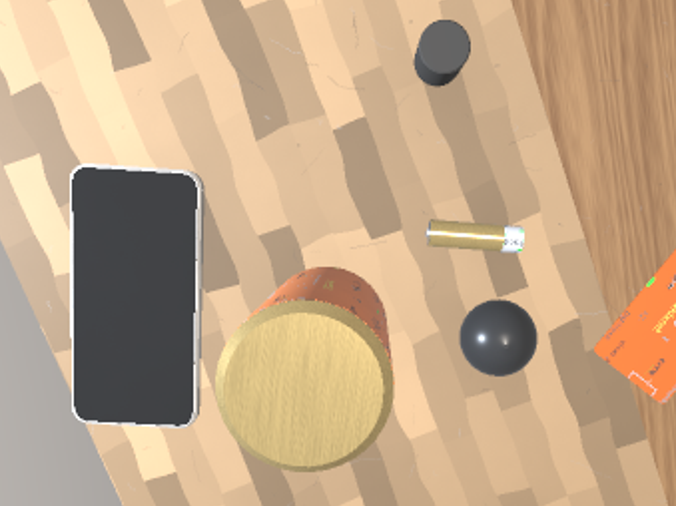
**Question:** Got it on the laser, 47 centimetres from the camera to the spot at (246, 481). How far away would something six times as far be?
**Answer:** 282 centimetres

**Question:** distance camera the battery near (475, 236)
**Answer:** 43 centimetres

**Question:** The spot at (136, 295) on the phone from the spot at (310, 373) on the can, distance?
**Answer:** 20 centimetres

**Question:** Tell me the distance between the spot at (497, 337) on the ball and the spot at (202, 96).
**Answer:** 26 centimetres

